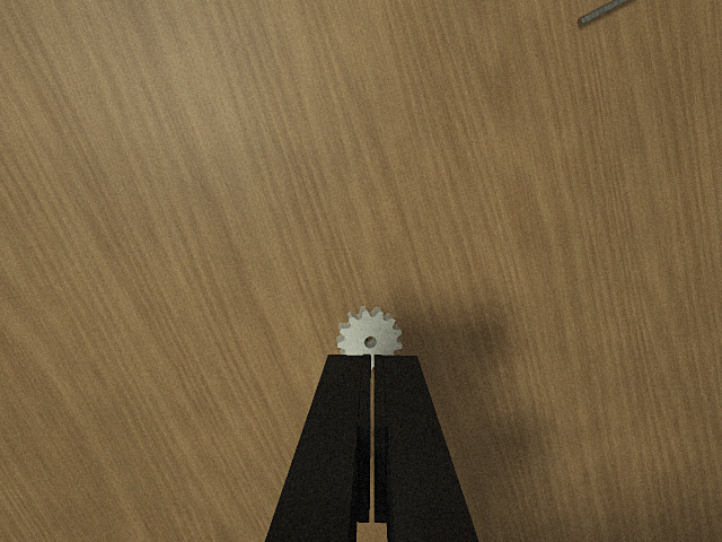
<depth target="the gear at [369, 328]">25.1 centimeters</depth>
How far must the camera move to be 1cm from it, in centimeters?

24.1

